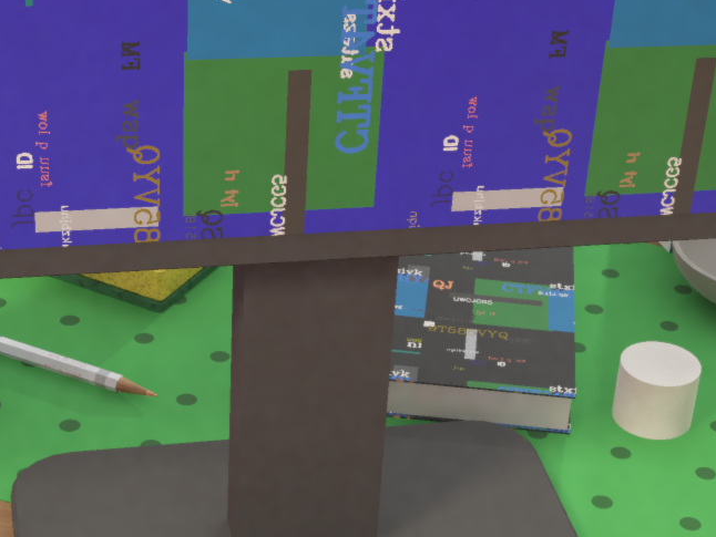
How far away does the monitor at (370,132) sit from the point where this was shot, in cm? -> 60.5
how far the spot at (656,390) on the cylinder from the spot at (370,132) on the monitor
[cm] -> 24.2
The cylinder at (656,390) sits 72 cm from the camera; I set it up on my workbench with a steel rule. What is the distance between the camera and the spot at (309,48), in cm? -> 53.5
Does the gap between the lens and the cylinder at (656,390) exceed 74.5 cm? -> no
